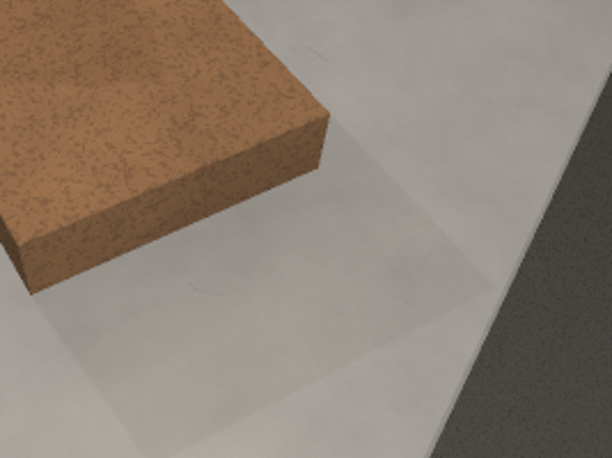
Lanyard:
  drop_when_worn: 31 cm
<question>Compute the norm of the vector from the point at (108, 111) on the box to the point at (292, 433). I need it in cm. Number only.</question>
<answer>16.2</answer>
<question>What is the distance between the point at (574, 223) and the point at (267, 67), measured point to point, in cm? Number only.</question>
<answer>120.6</answer>
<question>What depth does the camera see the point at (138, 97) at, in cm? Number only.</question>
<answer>36.8</answer>
